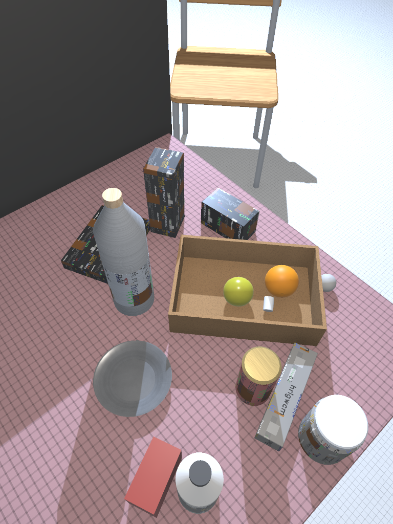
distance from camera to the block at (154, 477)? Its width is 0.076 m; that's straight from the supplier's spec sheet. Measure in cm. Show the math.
Physical size = 7.6 cm (your figure)
Edge pixels: (138, 469), (170, 484)
Size in pixels = √((170 - 138)² + (484 - 469)²) = 35 px
Focal length ≈ 400 px
Depth = focal length · physical size / size in pixels = 400 · 7.6 / 35 = 86.9 cm
